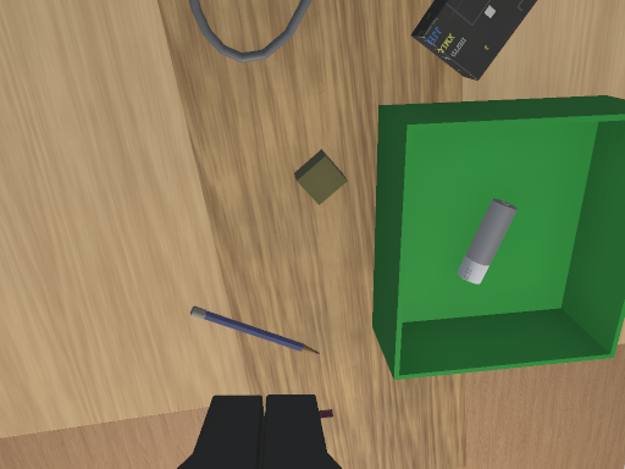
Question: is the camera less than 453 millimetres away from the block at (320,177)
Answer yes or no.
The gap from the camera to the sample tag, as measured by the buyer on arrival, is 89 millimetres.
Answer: Yes

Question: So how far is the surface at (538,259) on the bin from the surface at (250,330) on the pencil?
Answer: Roughly 261 millimetres

